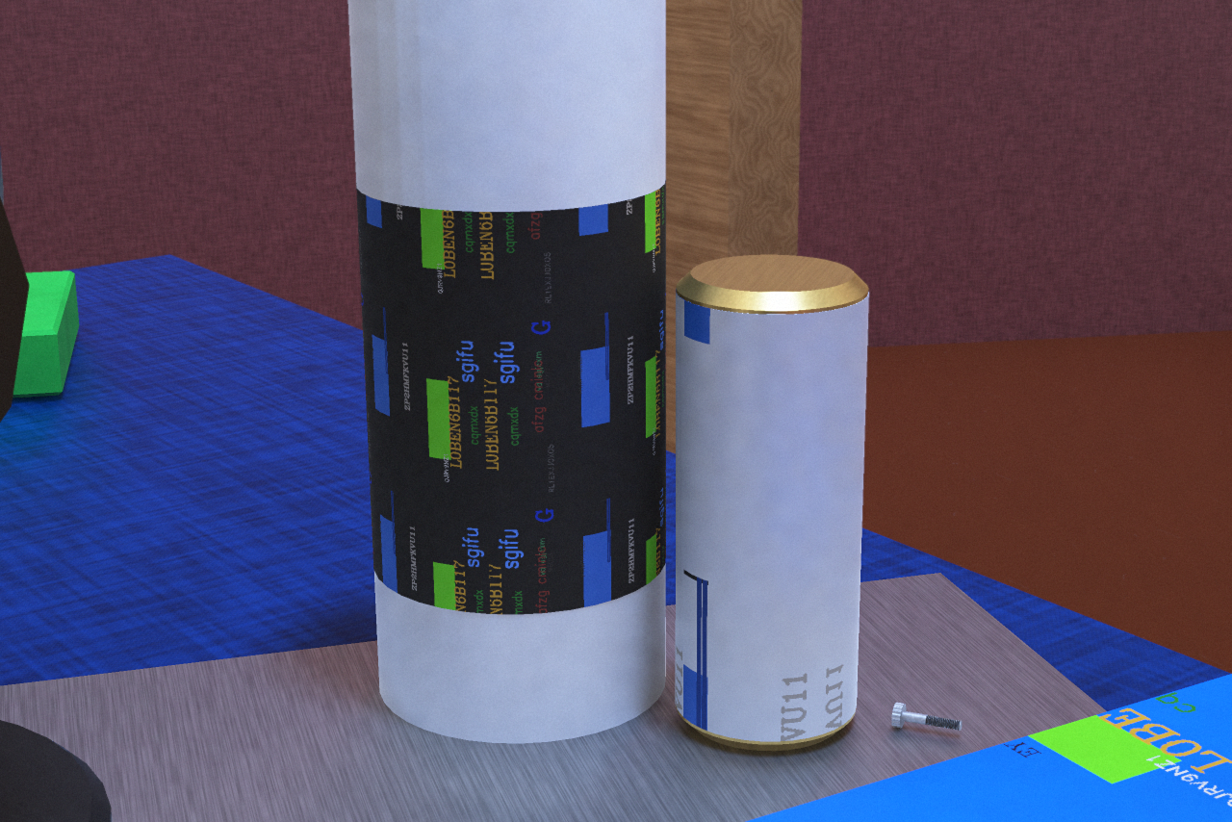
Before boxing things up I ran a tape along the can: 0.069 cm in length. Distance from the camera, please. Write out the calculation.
0.069 cm can't be right, so I'll go by the picture.
True size ≈ 13.9 cm
Edges: (772, 255), (772, 750)
Size in the image = 750 - 255 = 495 px
Focal length ≈ 2030 px
Distance from the camera = focal length · true size / size in the image = 2030 · 13.9 / 495 = 57.0 cm
